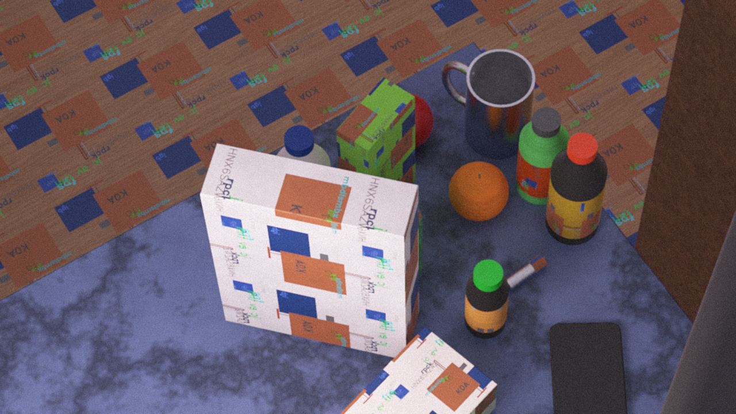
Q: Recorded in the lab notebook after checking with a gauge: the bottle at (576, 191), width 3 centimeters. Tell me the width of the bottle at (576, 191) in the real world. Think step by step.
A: True size ≈ 3.0 cm (given)
Answer: 3.0 cm
